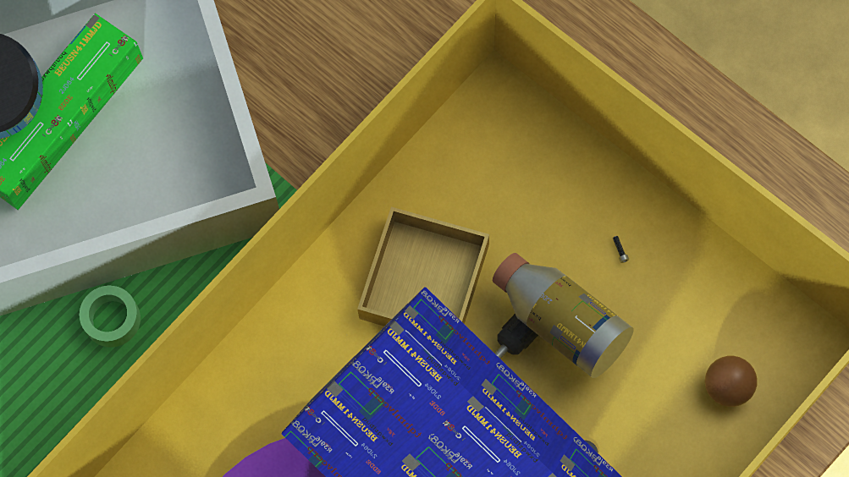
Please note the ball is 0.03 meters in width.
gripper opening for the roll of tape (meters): 0.04
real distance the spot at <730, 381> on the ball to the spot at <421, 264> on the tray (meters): 0.2
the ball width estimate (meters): 0.03
